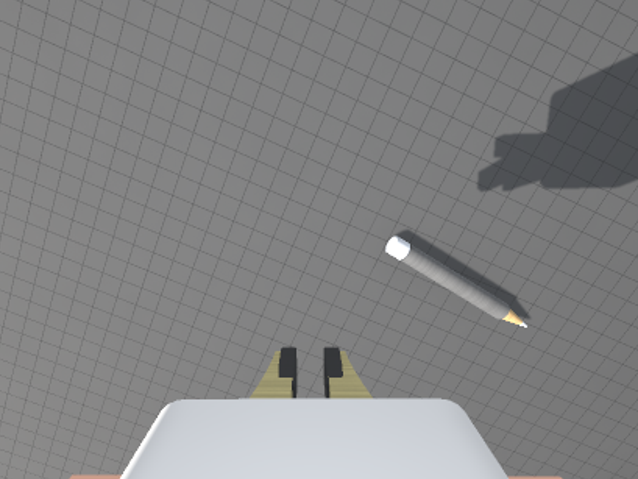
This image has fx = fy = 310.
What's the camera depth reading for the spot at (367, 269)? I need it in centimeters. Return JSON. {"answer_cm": 24}
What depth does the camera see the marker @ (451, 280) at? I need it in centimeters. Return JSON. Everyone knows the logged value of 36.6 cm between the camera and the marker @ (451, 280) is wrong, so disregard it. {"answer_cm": 23}
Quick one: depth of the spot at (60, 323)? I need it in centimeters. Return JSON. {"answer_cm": 24}
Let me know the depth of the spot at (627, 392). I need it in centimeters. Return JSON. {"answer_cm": 27.8}
